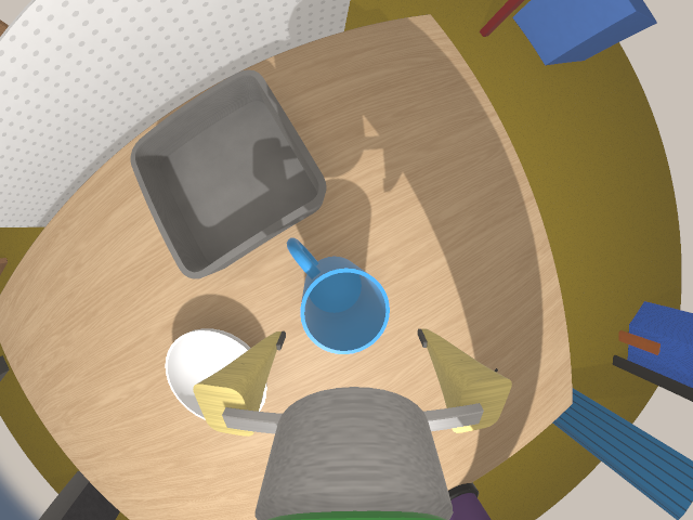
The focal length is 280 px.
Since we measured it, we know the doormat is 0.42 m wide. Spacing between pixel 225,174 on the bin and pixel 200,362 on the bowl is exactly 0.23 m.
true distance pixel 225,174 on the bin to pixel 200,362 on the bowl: 0.23 m.
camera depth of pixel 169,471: 0.31 m.
